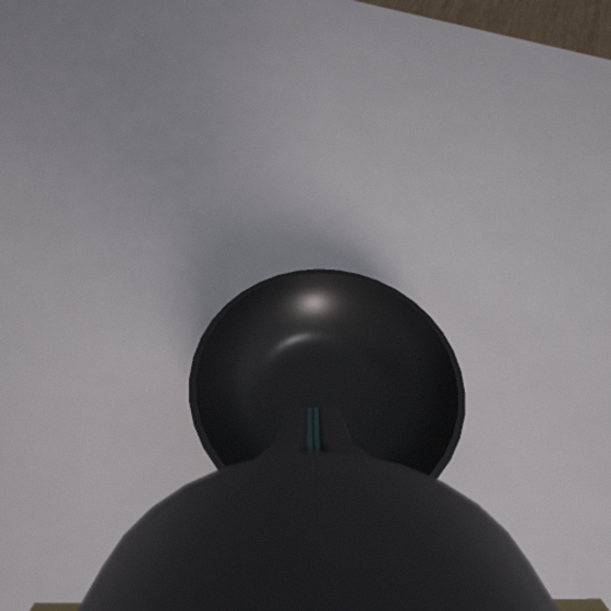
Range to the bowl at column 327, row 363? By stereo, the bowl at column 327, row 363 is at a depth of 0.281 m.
The stated value is 0.281 m.
